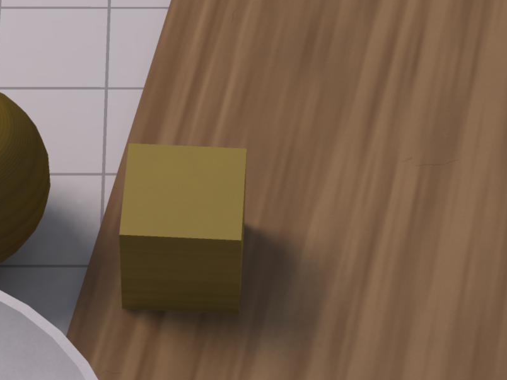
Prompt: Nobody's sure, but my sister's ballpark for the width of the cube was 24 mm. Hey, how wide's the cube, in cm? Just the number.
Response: 3.5

